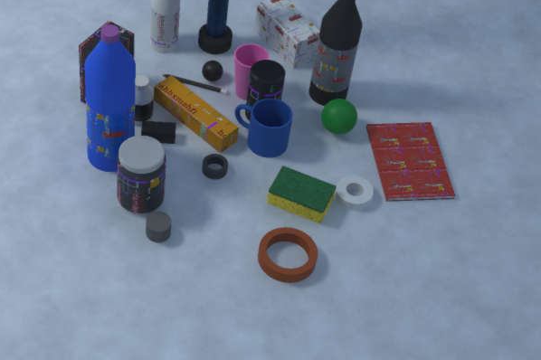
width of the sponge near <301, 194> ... 0.07 m
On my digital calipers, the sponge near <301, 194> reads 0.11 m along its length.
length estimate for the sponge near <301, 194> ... 0.11 m
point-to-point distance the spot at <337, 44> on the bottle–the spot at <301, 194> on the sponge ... 0.3 m
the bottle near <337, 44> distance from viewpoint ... 2.01 m
